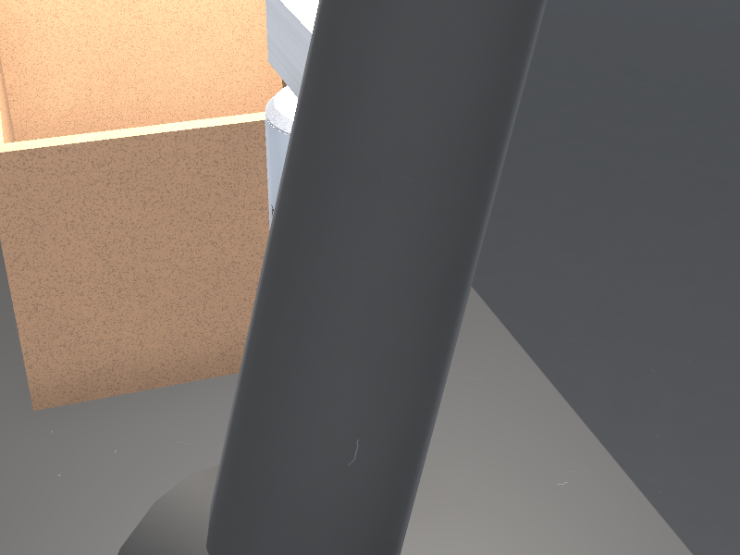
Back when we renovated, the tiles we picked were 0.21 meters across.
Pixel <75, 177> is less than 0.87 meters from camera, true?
Yes.

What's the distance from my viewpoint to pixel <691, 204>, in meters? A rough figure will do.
Approx. 2.87 meters.

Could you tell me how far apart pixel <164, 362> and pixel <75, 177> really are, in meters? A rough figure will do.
Approx. 0.14 meters.

